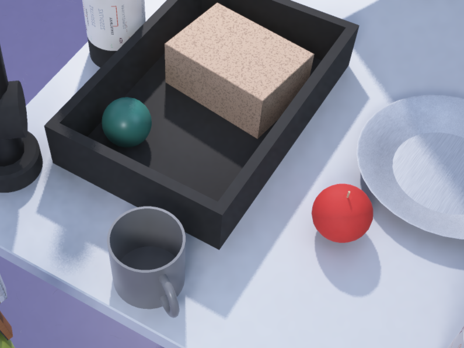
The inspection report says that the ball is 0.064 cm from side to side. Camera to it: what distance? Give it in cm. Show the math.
0.064 cm can't be right, so I'll go by the picture.
Physical span ≈ 6.4 cm
Edges: (102, 122), (151, 122)
Span in the image = 151 − 102 = 49 px
Focal length ≈ 700 px
Depth = focal length × physical span / span in the image = 700 × 6.4 / 49 = 91.4 cm
